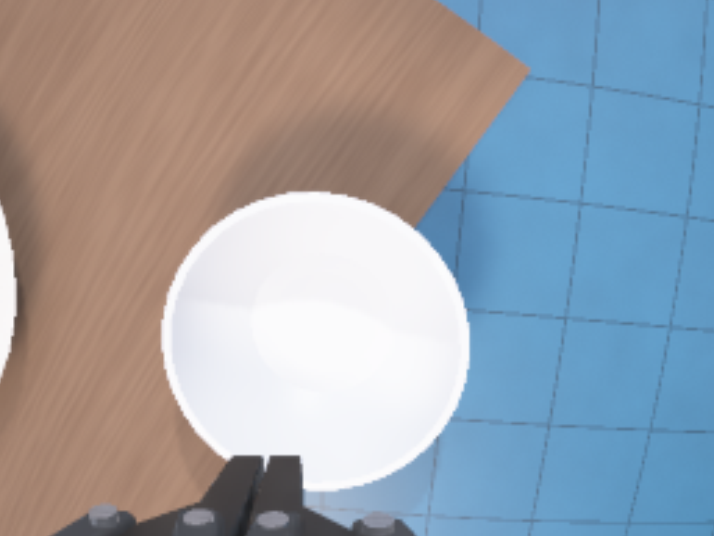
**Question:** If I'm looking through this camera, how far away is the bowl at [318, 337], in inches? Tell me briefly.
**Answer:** 10.6 inches or so.

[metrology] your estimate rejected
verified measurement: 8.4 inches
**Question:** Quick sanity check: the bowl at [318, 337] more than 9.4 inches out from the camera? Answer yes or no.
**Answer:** No

